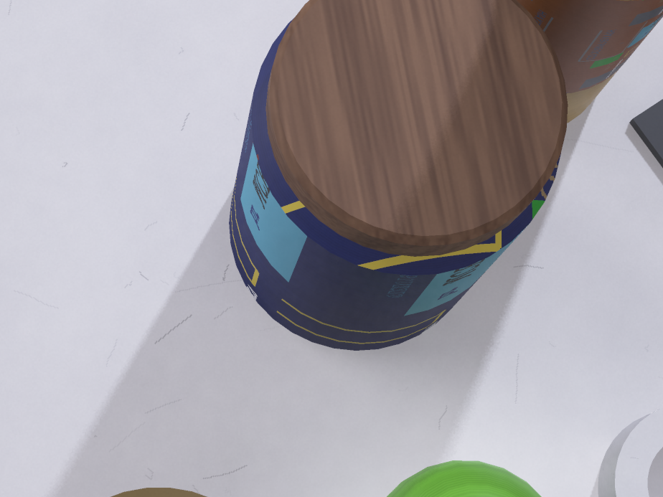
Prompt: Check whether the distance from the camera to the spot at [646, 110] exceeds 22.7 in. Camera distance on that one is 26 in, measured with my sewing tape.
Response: yes

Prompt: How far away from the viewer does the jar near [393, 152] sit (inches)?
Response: 18.8 in

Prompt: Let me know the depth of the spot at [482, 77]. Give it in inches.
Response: 19.2 in

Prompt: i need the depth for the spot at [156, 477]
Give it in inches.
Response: 23.9 in

